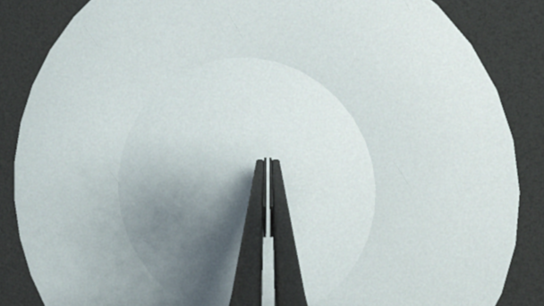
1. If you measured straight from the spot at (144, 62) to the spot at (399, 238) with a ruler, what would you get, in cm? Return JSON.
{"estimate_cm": 14.3}
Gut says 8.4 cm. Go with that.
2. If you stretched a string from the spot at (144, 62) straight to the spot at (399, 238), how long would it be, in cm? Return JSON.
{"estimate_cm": 14.3}
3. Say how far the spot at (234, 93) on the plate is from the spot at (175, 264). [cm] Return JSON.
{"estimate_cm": 9.1}
